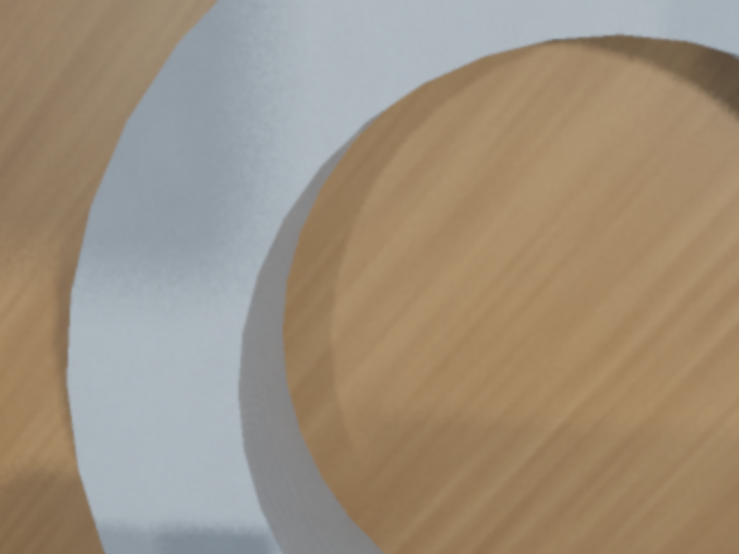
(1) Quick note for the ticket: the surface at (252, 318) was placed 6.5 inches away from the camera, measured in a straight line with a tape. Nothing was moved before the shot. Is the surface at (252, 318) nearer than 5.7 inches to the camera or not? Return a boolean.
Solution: False
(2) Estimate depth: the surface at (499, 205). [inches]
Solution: 7.2
